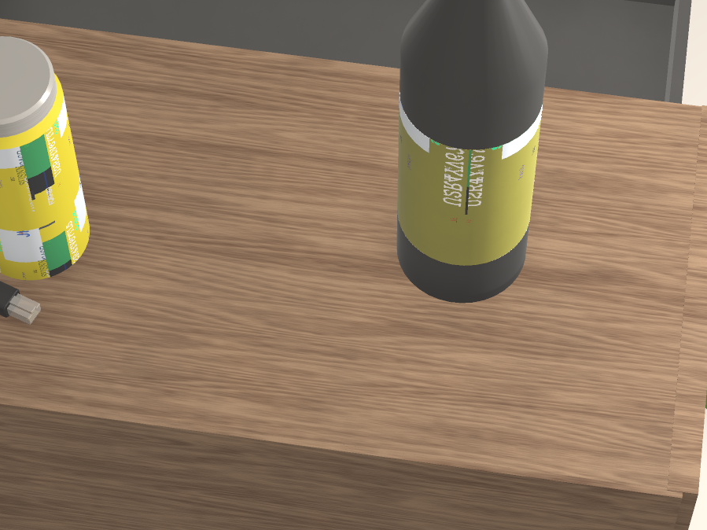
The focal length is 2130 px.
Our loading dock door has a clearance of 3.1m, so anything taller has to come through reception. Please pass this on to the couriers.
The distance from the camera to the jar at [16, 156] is 1.129m.
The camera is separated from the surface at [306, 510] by 1.243m.
